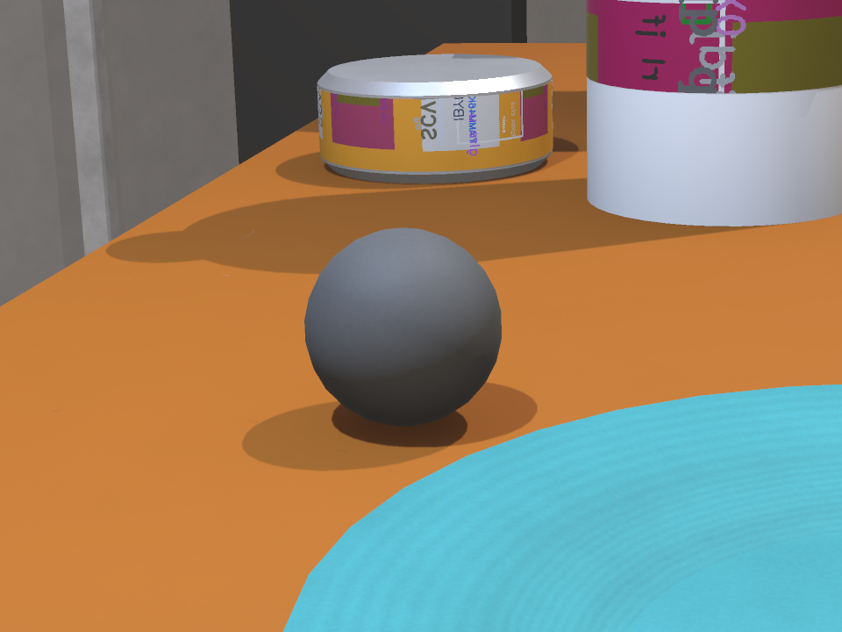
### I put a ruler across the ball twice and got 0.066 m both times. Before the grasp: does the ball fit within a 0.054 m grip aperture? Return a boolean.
false

